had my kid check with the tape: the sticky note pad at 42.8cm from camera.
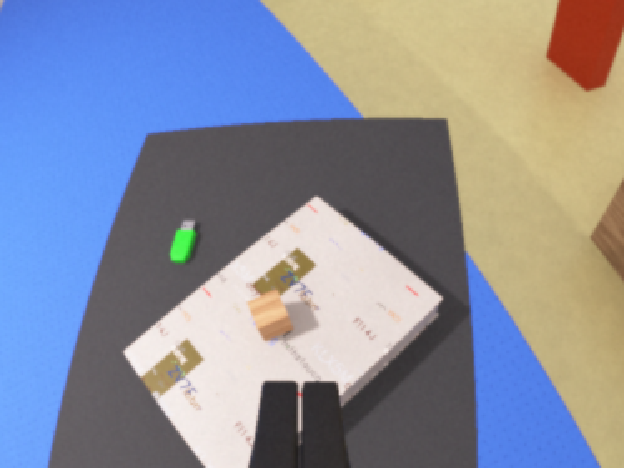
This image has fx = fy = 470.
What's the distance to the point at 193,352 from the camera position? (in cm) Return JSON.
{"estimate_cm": 33.4}
